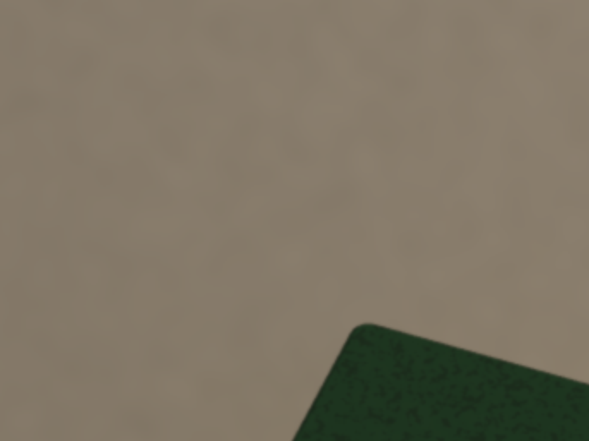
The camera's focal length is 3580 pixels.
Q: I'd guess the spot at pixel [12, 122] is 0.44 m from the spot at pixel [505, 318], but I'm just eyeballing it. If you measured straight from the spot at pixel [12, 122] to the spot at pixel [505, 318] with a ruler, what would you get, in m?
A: 0.1
